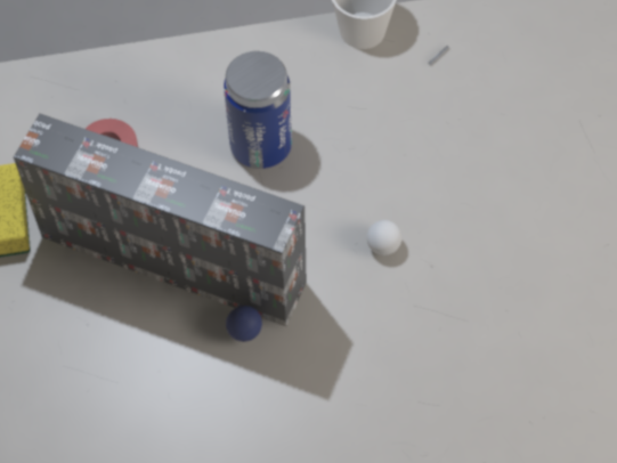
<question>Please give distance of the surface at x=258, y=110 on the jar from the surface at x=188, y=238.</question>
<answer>0.18 m</answer>
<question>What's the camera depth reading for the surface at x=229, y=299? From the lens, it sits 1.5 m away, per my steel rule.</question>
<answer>1.5 m</answer>
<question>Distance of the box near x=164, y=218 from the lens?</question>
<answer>1.4 m</answer>
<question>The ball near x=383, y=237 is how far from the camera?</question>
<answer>1.51 m</answer>
